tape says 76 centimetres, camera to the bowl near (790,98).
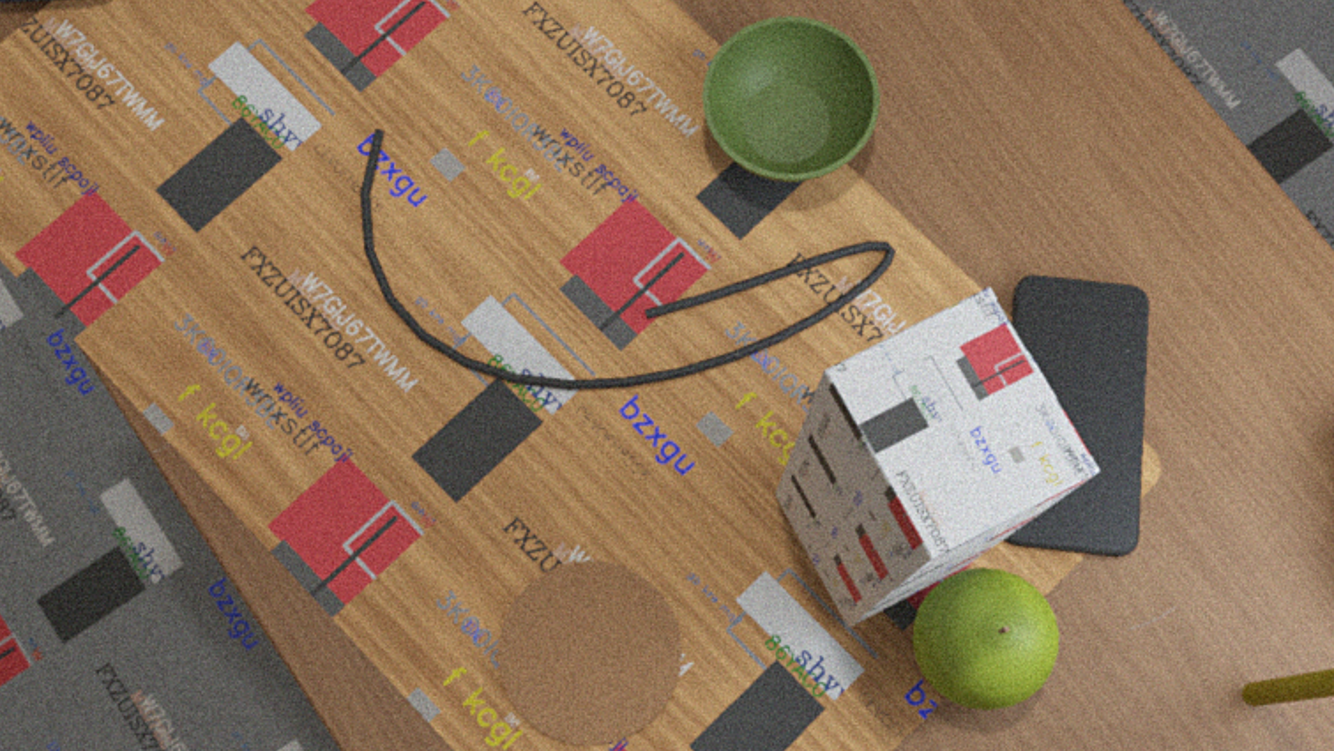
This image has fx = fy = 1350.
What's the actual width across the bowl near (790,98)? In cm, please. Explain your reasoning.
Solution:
Depth ≈ 76.0 cm (as stated)
Endpoints: (704, 98), (879, 98)
Size in the image = 879 − 704 = 175 px
Real size = depth × size in the image / focal length = 76.0 × 175 / 1350 = 9.9 cm
